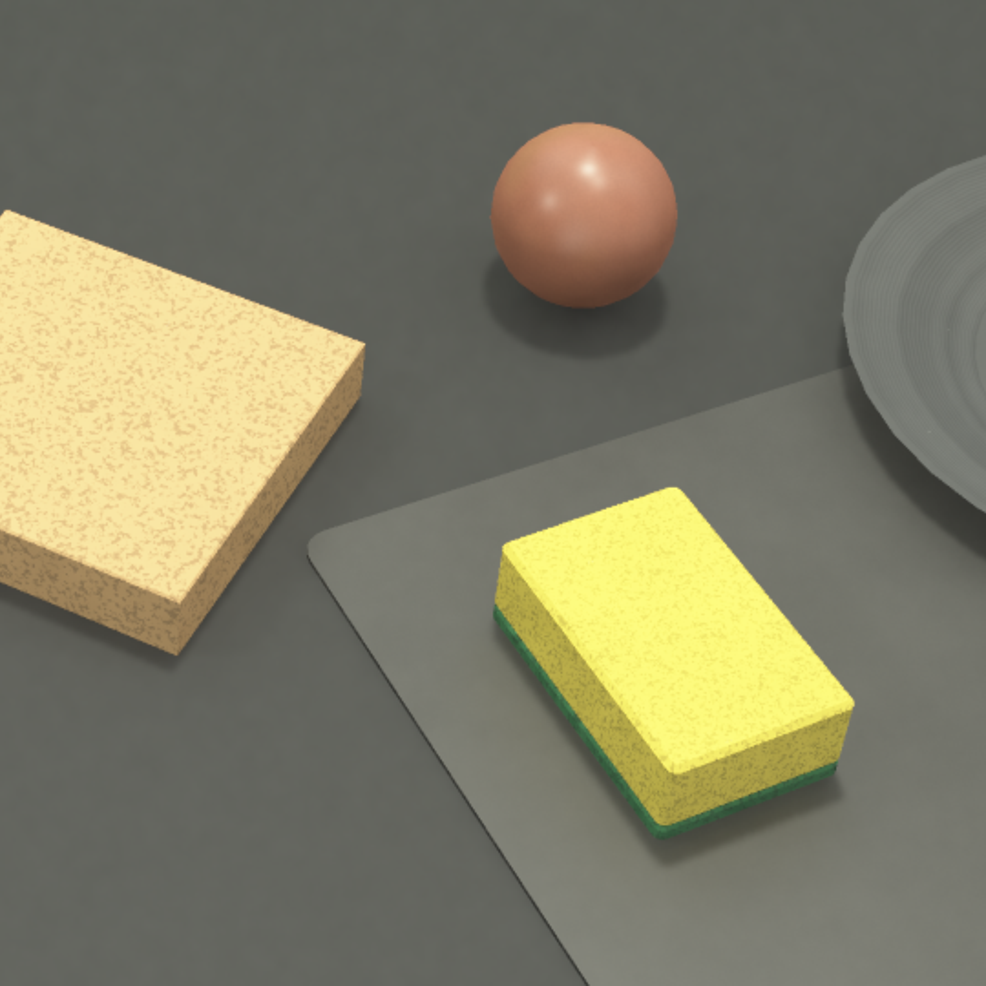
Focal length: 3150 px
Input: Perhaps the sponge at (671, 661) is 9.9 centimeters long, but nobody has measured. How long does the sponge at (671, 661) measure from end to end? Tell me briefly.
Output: 10.9 centimeters.
